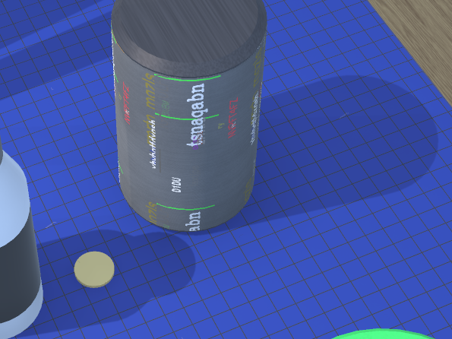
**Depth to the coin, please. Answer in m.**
0.6 meters

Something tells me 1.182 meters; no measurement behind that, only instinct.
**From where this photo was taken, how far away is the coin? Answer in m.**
0.6 meters

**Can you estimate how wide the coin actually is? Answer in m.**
0.019 meters

